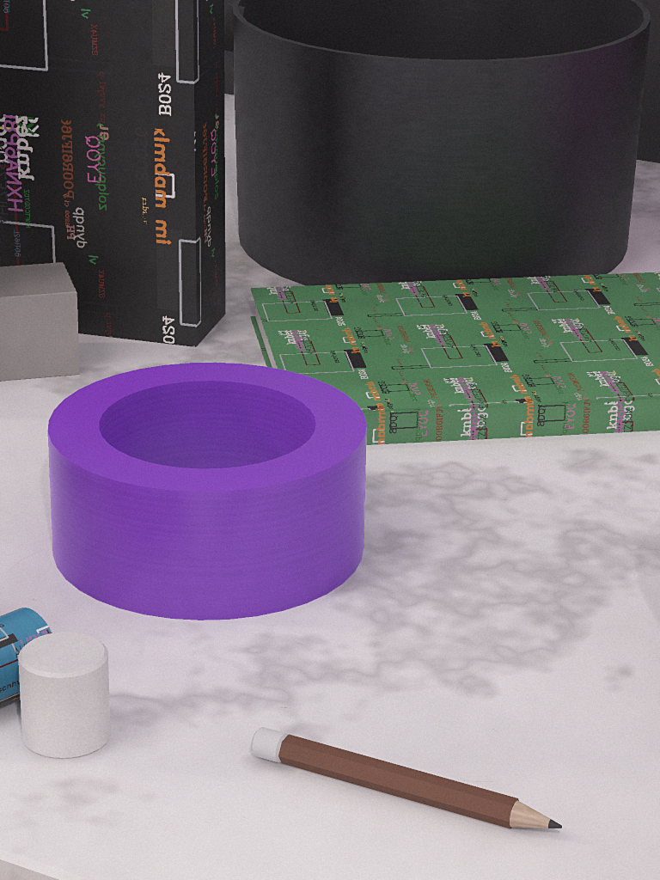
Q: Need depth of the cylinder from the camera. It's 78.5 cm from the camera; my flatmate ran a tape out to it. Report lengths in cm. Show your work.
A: Depth = 78.5 cm (given)
So the depth is 78.5 cm.
